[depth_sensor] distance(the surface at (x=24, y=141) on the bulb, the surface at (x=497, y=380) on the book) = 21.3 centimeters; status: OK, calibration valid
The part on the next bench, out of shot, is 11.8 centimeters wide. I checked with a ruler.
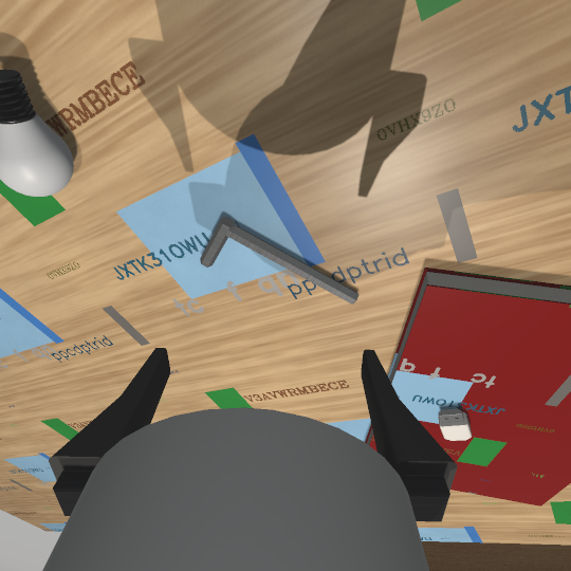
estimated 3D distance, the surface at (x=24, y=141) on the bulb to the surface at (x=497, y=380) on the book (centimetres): 21.3
